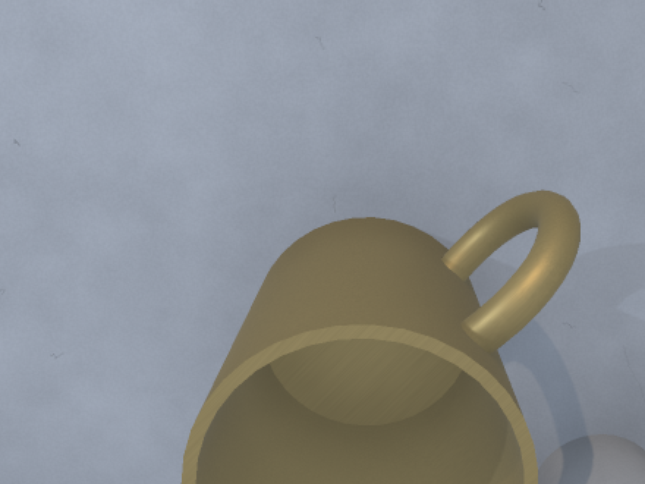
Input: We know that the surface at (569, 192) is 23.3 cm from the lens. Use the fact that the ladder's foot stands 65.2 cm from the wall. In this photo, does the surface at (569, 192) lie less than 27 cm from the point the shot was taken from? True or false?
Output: True
